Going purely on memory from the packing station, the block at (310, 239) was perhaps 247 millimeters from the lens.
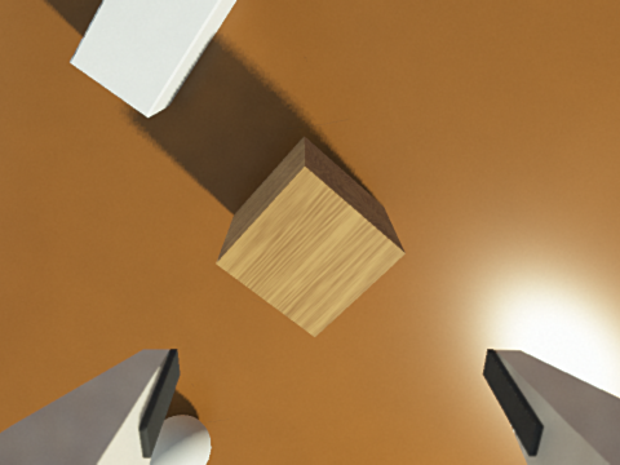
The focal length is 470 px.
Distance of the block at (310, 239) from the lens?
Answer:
203 millimeters
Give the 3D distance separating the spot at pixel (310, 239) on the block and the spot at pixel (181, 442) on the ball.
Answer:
169 millimeters
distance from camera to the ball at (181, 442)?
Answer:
286 millimeters
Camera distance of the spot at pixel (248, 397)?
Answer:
312 millimeters
